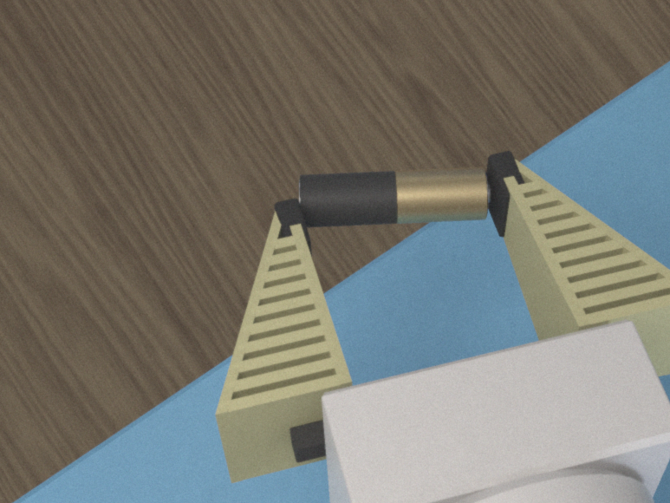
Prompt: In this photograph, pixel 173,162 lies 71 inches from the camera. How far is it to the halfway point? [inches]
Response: 35.5 inches

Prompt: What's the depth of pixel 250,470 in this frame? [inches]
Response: 16.2 inches

